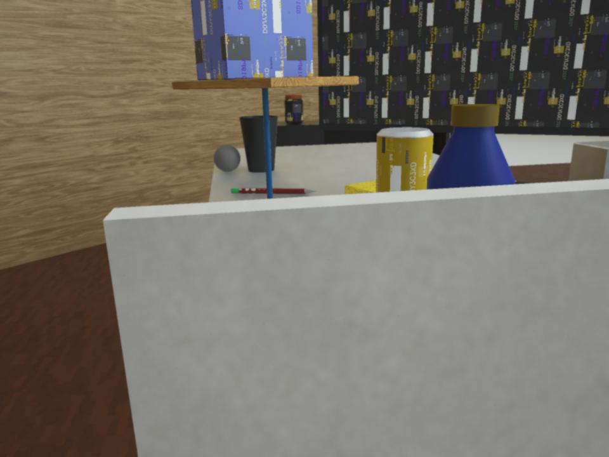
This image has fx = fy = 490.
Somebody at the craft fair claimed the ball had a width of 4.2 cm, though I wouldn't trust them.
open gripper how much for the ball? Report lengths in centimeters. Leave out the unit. 5.4
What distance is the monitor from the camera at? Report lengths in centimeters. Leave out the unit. 73.4
